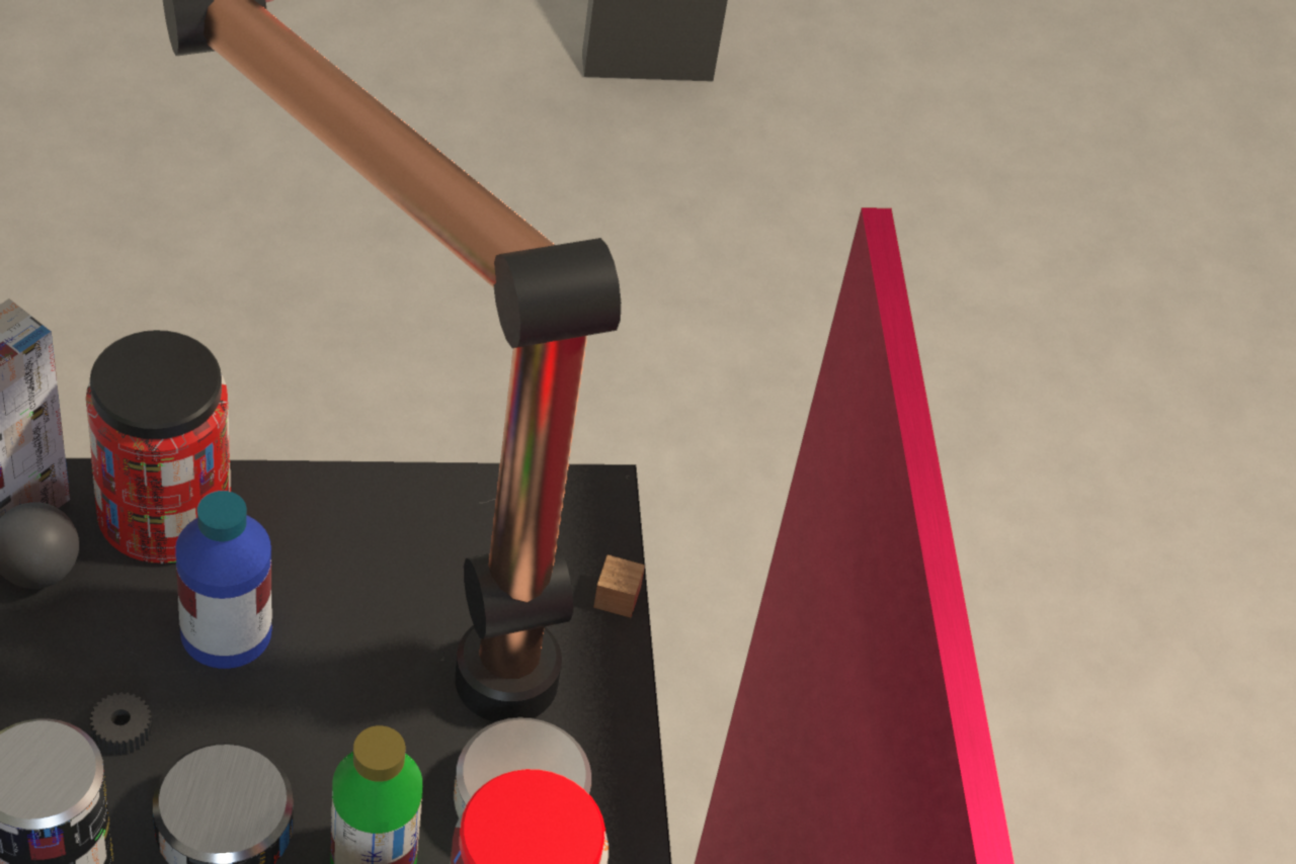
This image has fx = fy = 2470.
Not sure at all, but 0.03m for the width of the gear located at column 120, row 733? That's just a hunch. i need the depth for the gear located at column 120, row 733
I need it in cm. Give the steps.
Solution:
True size ≈ 3.8 cm
Opposite edges: (90, 723), (151, 723)
Apparent size = 151 - 90 = 61 px
Distance from the camera = focal length * true size / apparent size = 2470 * 3.8 / 61 = 153.9 cm
